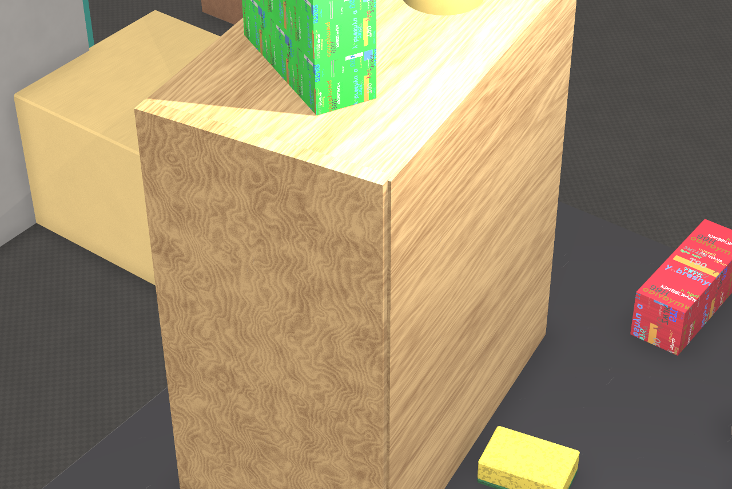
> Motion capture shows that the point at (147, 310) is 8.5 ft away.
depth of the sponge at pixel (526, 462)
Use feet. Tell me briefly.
5 ft from the camera.
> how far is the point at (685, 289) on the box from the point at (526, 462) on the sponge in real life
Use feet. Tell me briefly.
Straight line: 1 ft.
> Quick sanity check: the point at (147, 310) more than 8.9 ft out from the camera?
no
